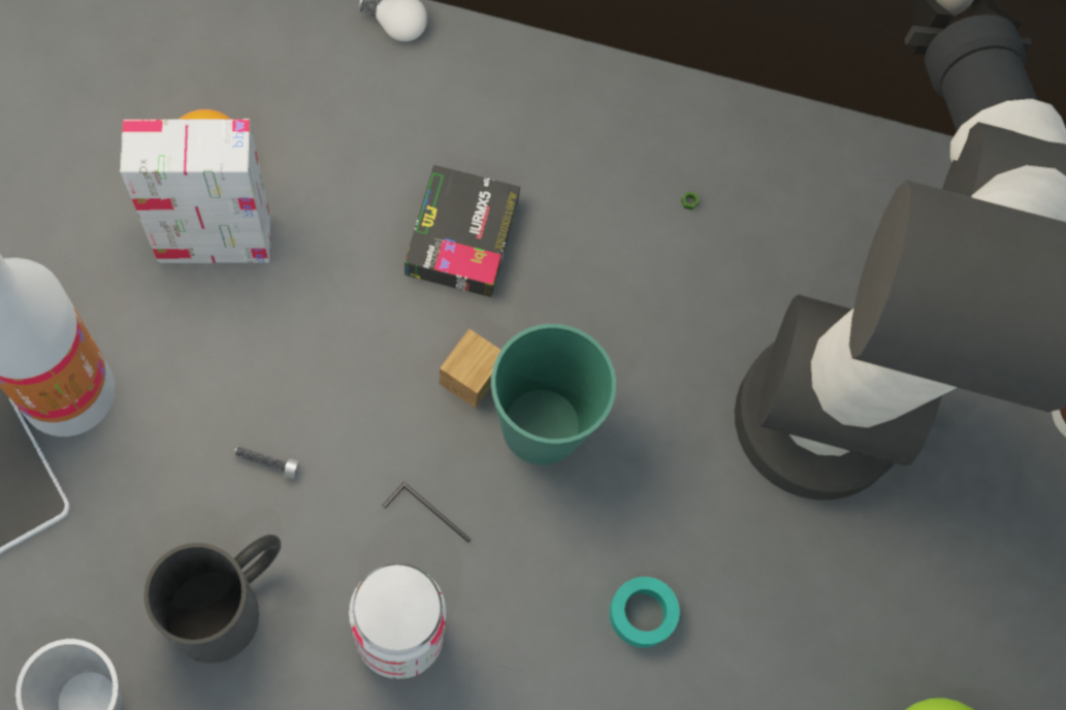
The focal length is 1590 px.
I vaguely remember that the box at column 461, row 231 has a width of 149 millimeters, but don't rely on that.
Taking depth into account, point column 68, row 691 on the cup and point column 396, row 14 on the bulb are 606 millimeters apart.
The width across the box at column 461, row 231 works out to 74 millimeters.
